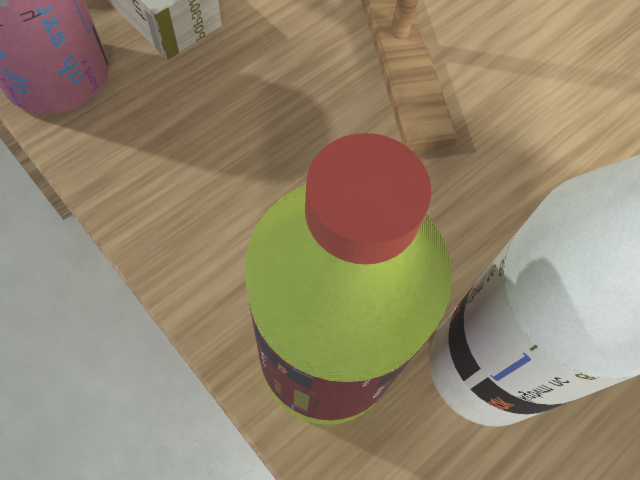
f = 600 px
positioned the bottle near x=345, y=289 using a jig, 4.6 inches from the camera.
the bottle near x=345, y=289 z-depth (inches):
4.6
